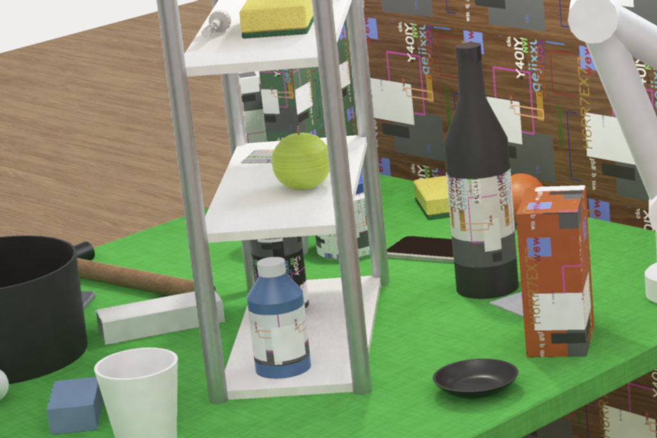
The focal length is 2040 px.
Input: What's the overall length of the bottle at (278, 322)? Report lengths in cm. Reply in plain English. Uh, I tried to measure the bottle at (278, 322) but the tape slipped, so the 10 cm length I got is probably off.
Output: Somewhere around 13 cm.
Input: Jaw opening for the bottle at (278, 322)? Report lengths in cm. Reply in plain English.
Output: Somewhere near 6 cm.
